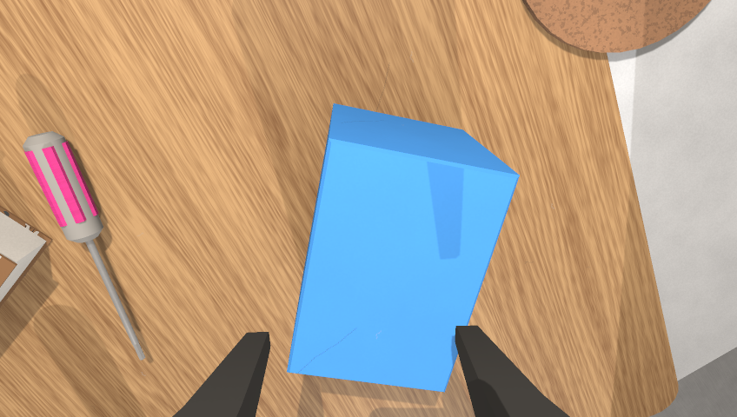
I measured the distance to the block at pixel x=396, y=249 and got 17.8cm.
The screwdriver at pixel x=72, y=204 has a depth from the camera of 23.7cm.
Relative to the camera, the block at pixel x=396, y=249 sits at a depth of 17.8cm.
